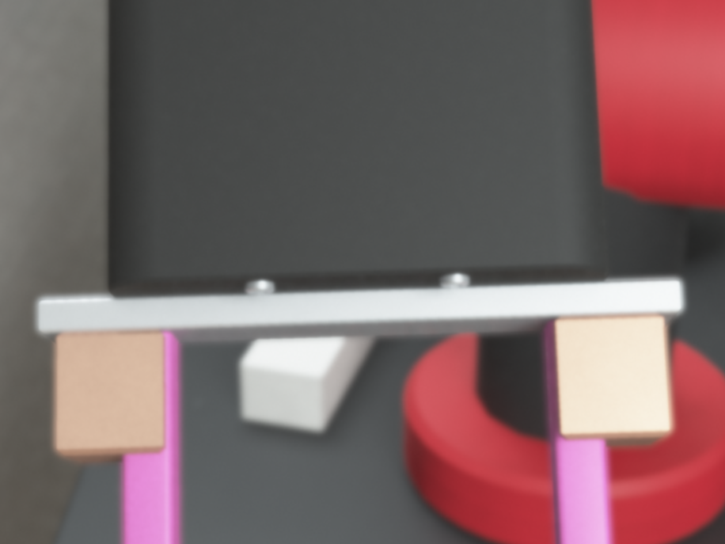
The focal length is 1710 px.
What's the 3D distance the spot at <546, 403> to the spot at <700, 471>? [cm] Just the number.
6.6
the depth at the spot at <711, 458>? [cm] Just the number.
68.1
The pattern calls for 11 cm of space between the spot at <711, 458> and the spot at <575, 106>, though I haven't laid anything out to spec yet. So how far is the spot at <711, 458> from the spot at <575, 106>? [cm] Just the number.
40.8
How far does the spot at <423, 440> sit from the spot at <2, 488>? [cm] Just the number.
48.3
